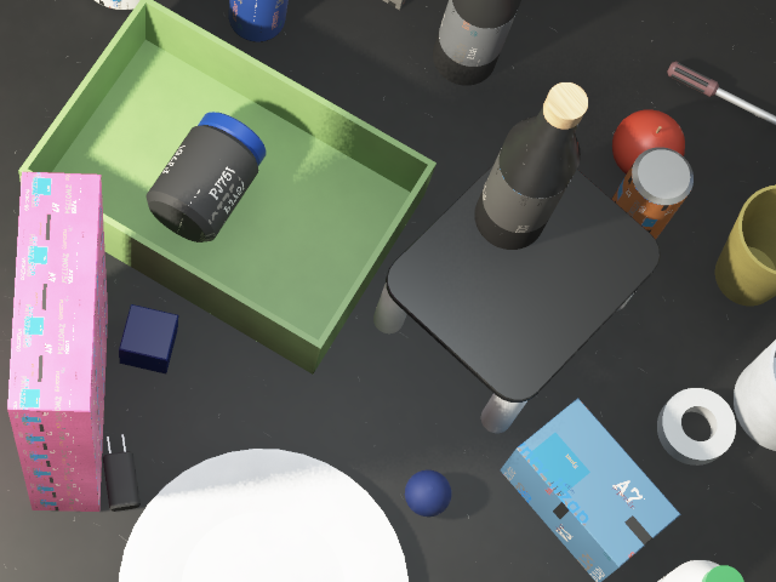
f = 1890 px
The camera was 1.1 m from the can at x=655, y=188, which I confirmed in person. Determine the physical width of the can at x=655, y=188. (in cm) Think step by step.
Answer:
Distance = 110.0 cm (your figure)
Opposite edges: (630, 169), (679, 204)
Span in pixels = √((679 - 630)² + (204 - 169)²) = 60 px
Physical span = distance · span in pixels / focal length = 110.0 · 60 / 1890 = 3.5 cm
